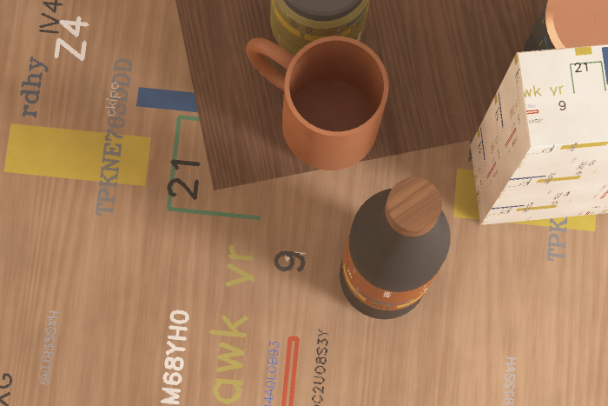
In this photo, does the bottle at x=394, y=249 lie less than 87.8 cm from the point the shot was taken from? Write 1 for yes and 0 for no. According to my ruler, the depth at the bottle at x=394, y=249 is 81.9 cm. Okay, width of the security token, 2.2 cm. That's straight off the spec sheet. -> 1.
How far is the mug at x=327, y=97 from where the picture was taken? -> 97.9 cm.
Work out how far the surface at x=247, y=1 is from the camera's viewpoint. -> 99.4 cm.
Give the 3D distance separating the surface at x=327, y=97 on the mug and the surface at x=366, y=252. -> 16.5 cm.
